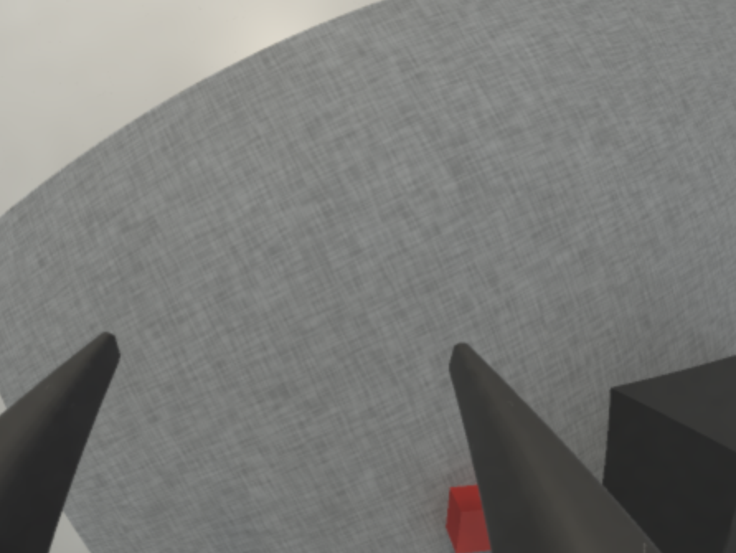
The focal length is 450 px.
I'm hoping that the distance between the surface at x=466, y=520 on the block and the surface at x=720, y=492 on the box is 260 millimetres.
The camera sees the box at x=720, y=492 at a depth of 109 millimetres.
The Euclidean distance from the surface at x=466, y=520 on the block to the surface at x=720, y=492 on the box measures 105 millimetres.
